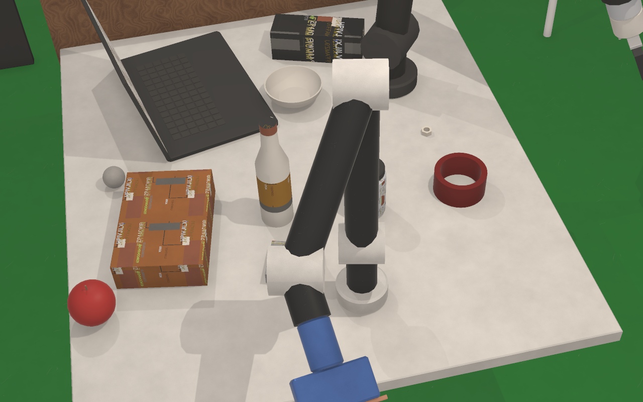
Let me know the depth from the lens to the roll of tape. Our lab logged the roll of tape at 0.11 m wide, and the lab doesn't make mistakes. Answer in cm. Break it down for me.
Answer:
Actual span: about 11.0 cm (your figure)
Edge pixels: (433, 178), (485, 182)
Span in the image = sqrt((485 - 433)^2 + (182 - 178)^2) = 52 px
Focal length: about 910 px
Distance from the camera = focal length * actual span / span in the image = 910 * 11.0 / 52 = 192.5 cm
